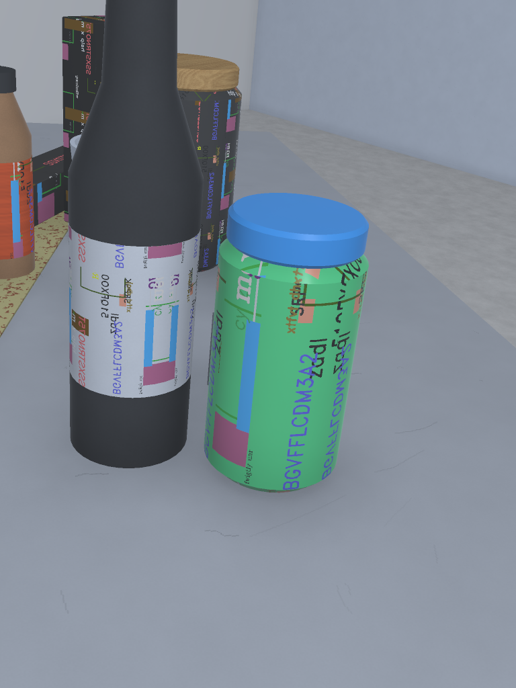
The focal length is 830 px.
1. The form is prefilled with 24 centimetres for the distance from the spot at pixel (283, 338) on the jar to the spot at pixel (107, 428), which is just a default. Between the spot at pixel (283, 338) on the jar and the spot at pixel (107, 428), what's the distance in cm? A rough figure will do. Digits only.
10
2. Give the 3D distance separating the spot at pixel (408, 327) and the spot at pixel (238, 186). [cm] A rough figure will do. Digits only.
35
